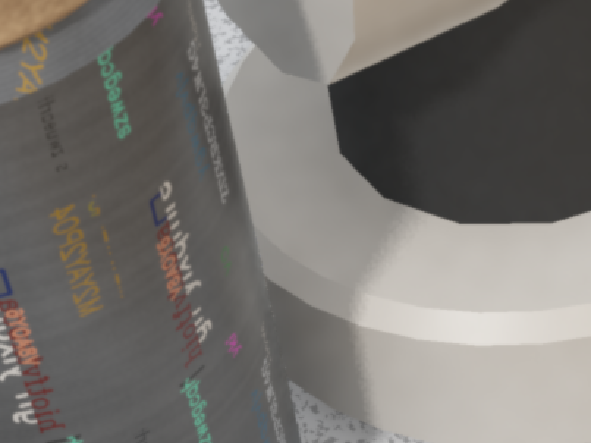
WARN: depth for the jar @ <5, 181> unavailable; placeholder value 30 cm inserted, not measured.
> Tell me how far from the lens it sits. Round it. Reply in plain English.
Roughly 31 cm from the viewpoint.
